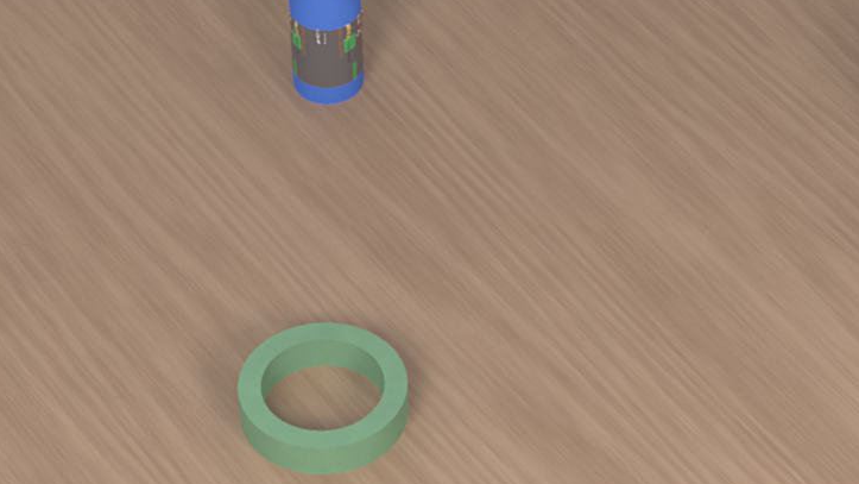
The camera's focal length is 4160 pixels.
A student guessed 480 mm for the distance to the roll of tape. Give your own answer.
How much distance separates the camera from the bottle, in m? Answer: 2.71m
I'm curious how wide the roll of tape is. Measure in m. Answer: 0.1m
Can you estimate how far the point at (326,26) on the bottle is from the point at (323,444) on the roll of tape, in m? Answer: 0.33m
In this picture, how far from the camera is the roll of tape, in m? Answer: 2.51m
